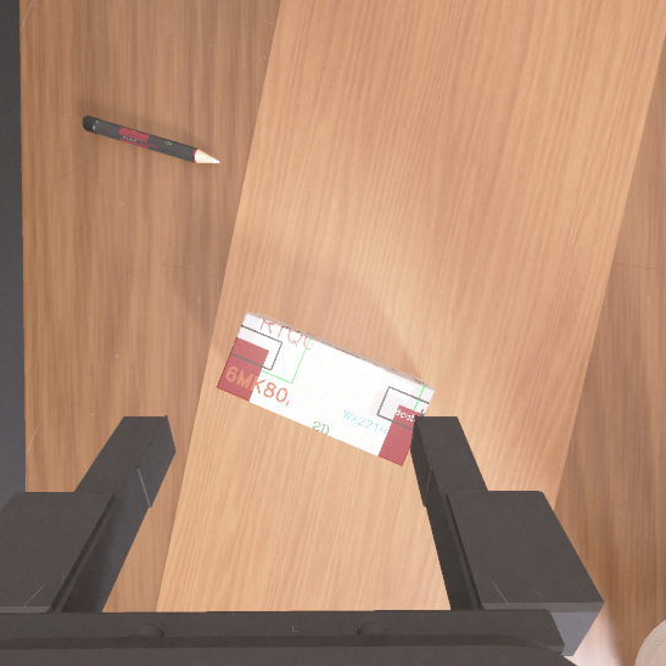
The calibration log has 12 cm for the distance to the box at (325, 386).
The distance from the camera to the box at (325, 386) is 12 cm.
